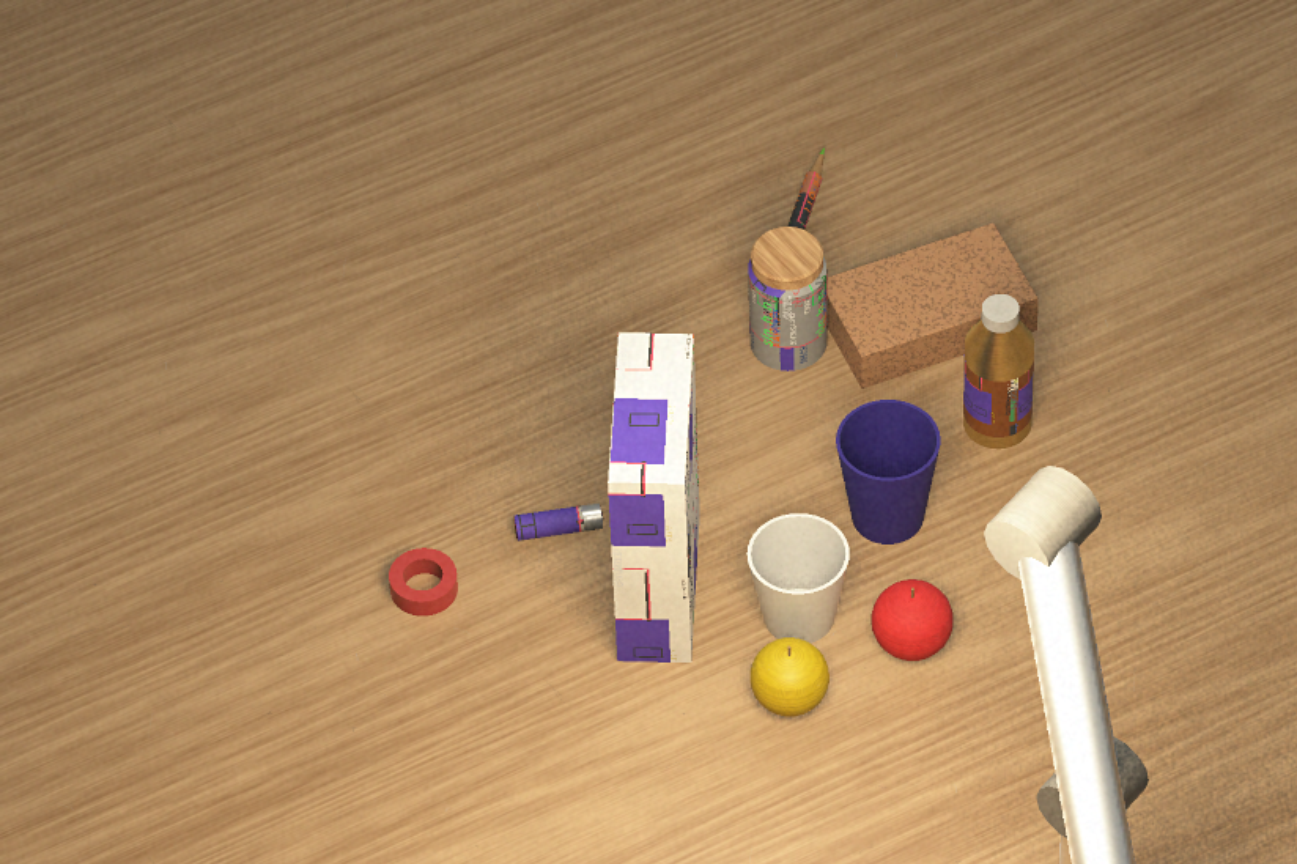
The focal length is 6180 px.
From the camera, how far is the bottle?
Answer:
16.3 ft.
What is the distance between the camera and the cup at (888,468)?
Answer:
16.4 ft.
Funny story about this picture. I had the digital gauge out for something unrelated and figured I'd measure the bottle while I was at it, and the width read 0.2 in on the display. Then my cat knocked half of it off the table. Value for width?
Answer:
That 0.2 in doesn't fit this picture. I'd estimate 0.2 ft.
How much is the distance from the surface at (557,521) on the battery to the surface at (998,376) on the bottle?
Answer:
1.2 ft.
